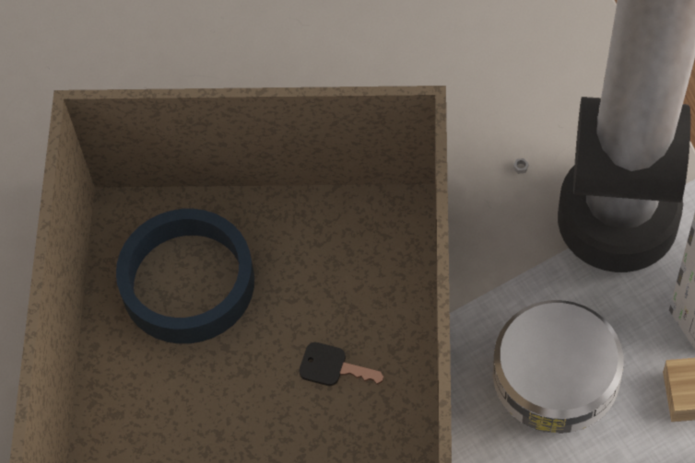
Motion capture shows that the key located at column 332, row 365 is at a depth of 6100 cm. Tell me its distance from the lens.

Roughly 116.1 cm. The 6100 cm figure must have the wrong number or unit.

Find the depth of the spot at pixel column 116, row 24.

approx. 131.3 cm

